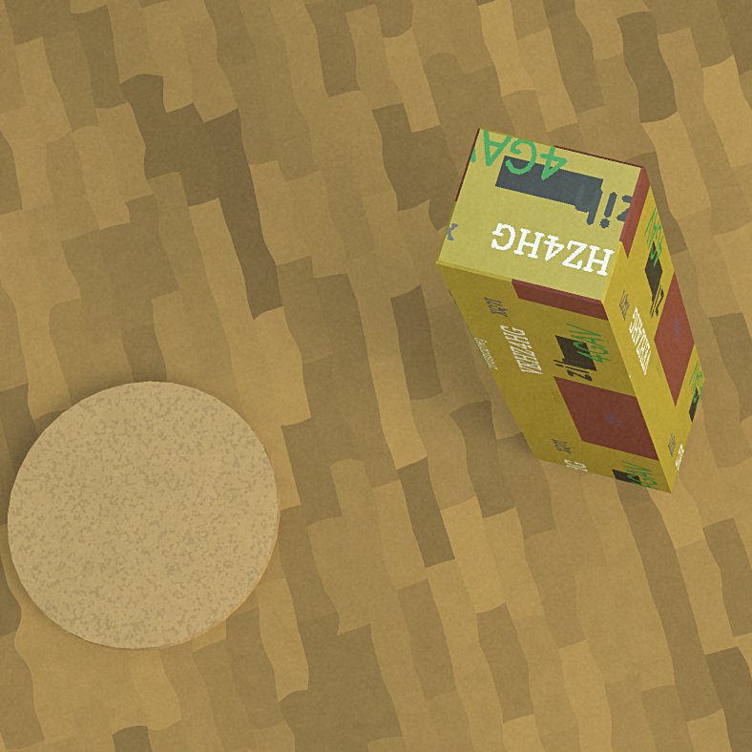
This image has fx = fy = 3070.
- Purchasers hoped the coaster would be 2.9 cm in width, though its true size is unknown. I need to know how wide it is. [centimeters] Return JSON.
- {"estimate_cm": 8.7}
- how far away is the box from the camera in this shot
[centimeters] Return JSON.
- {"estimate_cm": 78.8}
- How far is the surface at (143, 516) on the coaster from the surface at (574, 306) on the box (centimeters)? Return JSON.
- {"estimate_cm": 24.1}
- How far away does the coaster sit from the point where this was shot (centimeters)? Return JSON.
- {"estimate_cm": 97.3}
